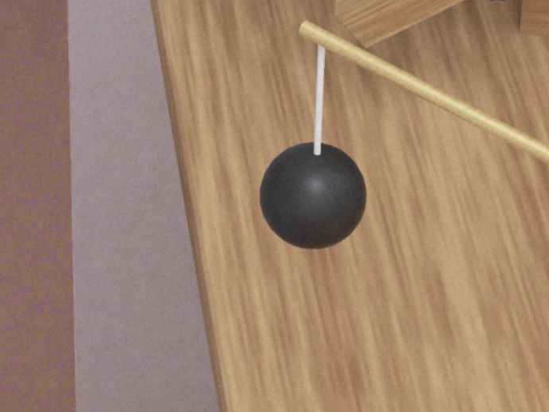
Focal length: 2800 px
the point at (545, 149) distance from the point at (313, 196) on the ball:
99 mm.
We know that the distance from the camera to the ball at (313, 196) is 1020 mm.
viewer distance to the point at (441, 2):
1284 mm.
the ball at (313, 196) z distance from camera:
1020 mm.
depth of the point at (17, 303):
2624 mm.
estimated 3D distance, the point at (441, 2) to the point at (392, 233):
109 mm.
